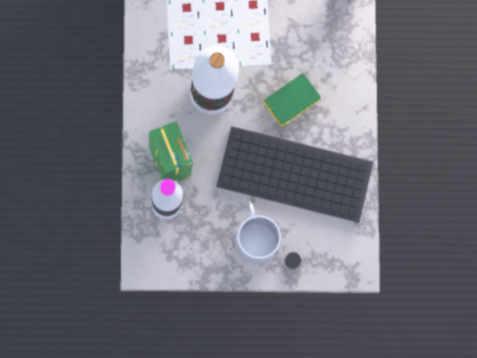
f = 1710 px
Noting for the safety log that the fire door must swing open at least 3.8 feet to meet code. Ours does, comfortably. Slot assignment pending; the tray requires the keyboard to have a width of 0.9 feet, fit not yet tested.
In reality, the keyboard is 0.4 feet wide.
